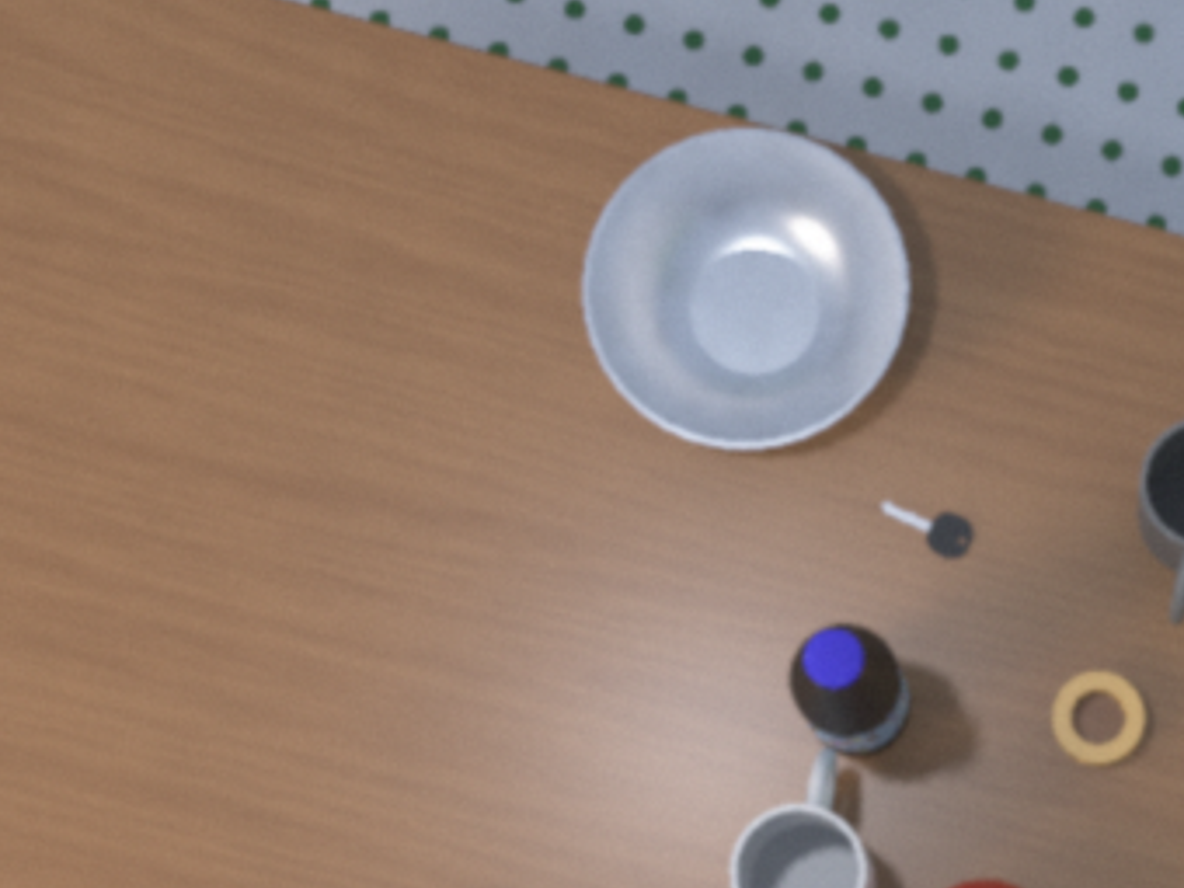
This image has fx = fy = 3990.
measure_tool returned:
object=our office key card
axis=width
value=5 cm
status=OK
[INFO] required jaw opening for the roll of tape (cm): 5
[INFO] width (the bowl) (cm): 18
